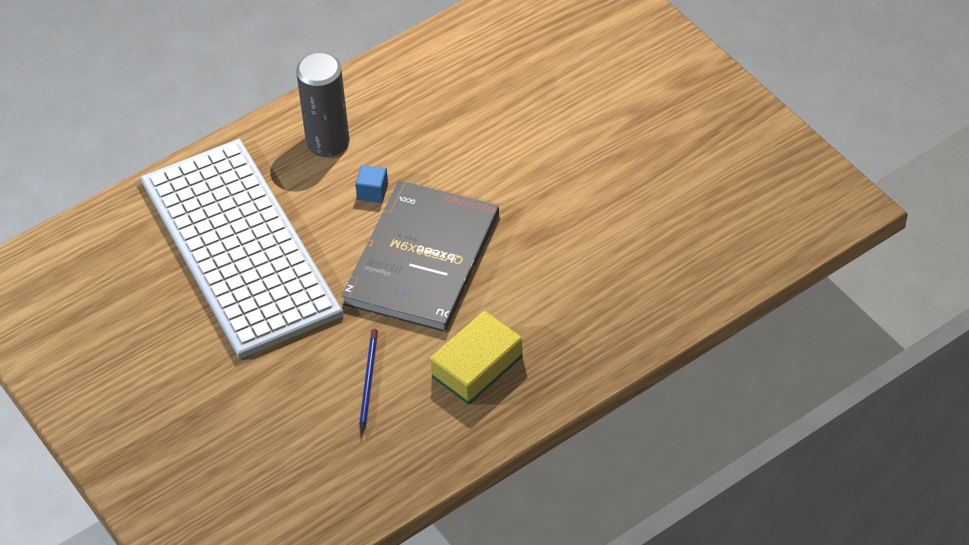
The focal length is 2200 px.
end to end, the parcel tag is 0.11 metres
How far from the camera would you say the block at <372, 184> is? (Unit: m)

2.6 metres

